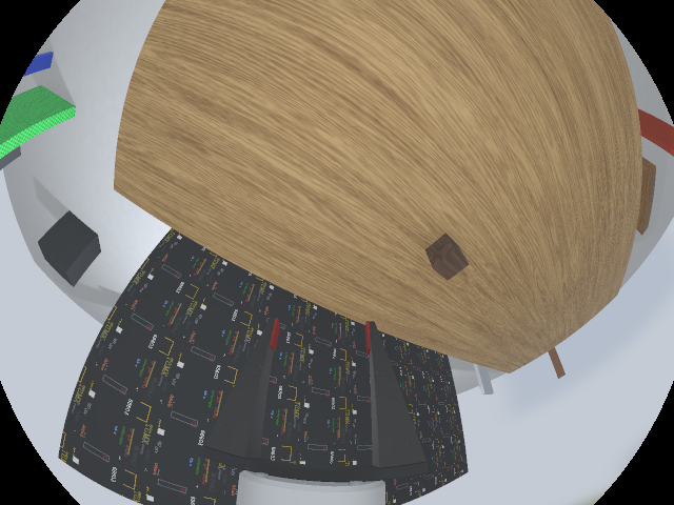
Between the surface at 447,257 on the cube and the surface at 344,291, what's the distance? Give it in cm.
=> 14.9 cm
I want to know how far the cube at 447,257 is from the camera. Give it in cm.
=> 22.5 cm
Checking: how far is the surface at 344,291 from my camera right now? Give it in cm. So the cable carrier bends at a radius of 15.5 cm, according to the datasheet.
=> 31.4 cm
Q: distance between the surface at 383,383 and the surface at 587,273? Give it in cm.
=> 61.6 cm
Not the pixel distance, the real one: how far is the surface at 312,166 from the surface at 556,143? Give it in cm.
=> 29.1 cm
